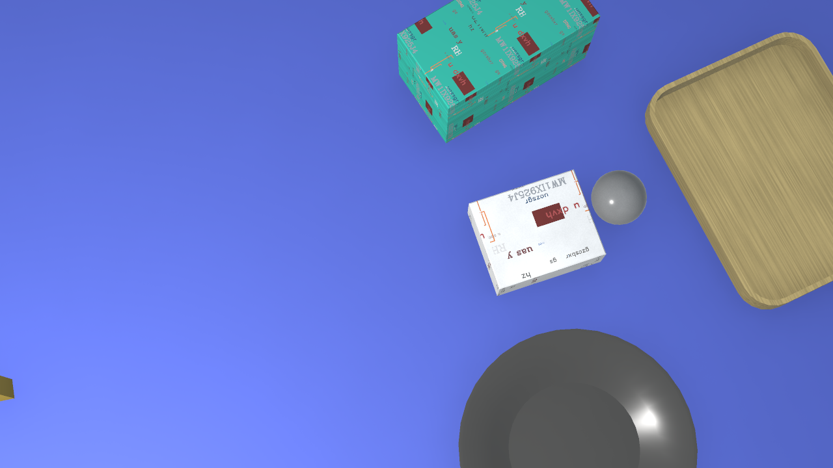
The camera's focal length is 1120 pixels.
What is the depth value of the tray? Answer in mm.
836 mm
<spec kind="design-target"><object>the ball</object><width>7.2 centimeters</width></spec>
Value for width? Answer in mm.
39 mm
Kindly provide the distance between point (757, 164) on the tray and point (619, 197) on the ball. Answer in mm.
122 mm
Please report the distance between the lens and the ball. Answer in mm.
793 mm
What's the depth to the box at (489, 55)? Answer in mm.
777 mm
